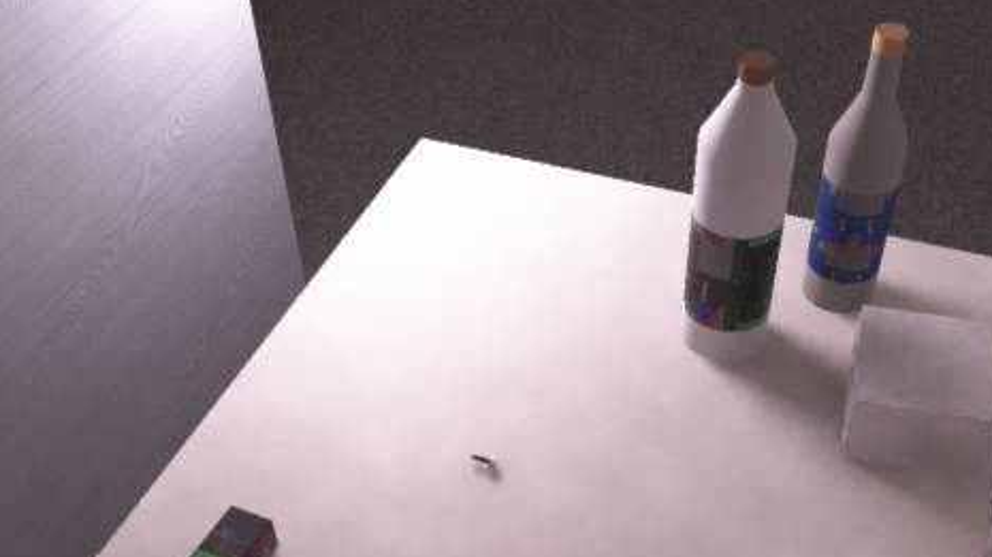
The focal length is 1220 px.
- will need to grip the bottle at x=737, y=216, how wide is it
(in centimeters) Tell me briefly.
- About 8.2 centimeters across.
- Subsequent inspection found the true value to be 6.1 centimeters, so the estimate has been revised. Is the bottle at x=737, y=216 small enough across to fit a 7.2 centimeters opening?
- yes
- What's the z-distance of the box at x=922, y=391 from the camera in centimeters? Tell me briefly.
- 81.7 centimeters from the camera.
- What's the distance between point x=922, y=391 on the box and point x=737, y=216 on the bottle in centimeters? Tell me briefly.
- It comes to 17.2 centimeters.
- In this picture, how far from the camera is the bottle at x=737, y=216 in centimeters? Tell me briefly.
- Depth: 82.2 centimeters.
